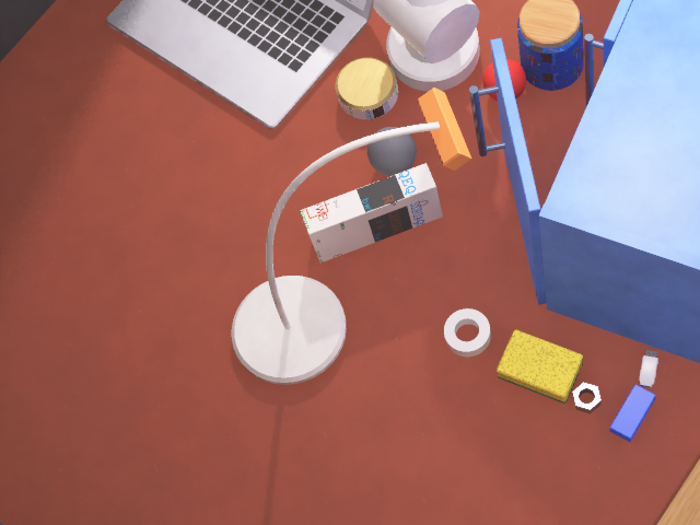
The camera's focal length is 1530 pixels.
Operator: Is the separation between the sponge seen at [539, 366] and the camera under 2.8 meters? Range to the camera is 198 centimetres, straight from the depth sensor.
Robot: yes
